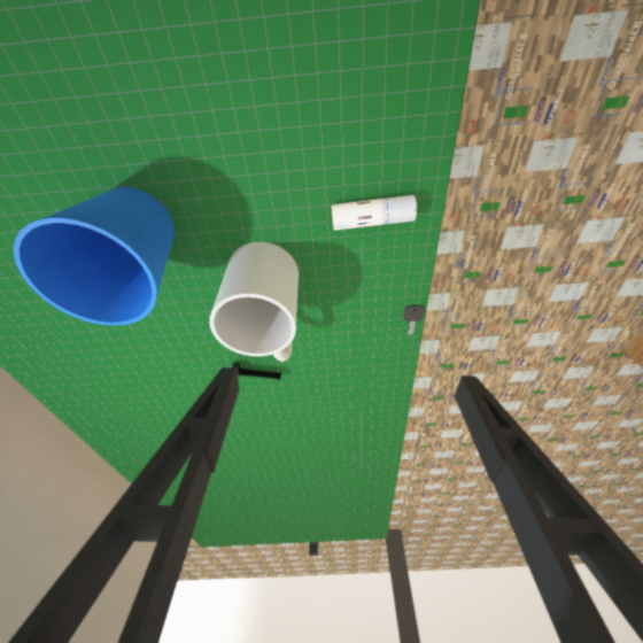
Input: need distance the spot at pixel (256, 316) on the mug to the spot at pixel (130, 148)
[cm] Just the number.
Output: 17.3
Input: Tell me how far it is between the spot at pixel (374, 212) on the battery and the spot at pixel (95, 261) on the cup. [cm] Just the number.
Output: 24.1
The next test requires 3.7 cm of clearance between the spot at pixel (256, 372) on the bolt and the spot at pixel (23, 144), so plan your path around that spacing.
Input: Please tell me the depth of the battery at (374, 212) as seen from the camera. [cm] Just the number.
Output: 27.9
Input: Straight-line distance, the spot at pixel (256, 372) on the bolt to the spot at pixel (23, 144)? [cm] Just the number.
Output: 30.1
